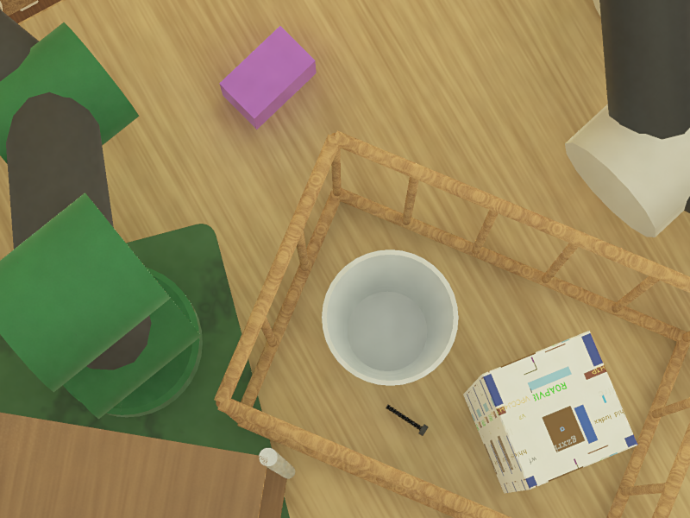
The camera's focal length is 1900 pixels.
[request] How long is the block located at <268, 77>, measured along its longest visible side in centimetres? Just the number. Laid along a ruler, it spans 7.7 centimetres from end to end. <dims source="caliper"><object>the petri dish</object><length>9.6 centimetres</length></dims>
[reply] 7.7
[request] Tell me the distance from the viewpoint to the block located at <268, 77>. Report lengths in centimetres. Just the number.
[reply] 164.3
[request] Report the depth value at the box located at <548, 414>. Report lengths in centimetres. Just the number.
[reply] 141
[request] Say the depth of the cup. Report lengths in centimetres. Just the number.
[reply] 165.3
